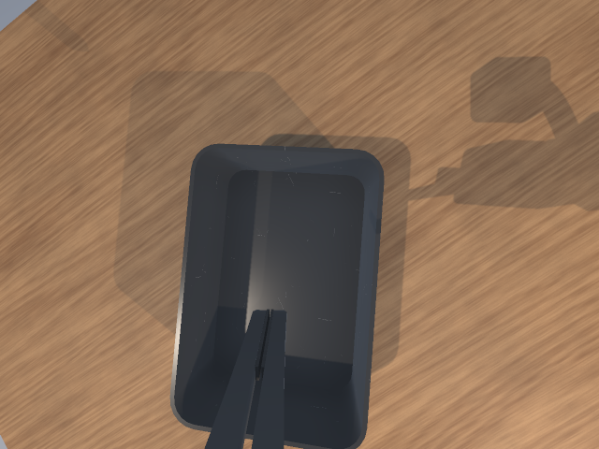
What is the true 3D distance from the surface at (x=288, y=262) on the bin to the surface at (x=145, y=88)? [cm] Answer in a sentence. That's roughly 24.5 centimetres.
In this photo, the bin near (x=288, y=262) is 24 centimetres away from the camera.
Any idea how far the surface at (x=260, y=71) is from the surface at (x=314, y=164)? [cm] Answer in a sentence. It comes to 12.9 centimetres.
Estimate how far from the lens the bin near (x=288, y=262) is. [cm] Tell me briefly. Using the given value, 24 centimetres.
